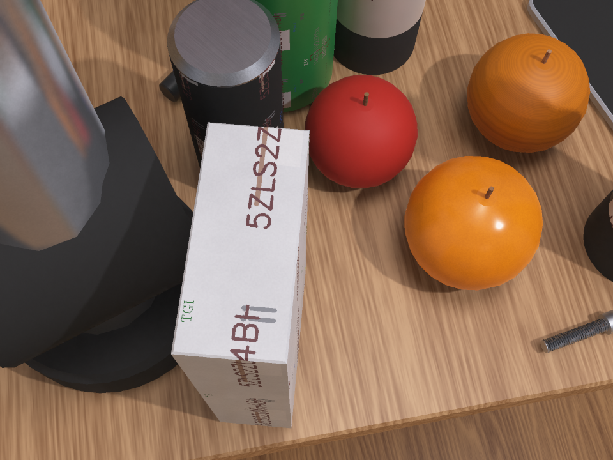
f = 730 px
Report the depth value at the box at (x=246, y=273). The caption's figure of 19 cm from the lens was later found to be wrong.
26 cm
